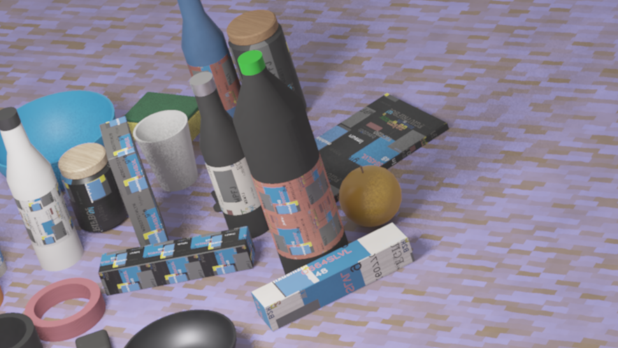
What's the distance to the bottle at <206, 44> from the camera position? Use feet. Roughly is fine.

12 feet

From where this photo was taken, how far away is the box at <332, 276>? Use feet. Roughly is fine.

11 feet

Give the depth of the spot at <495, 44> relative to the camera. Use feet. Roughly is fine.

13 feet

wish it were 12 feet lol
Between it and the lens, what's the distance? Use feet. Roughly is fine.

13 feet

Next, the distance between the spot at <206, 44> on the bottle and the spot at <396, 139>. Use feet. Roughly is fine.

1 foot

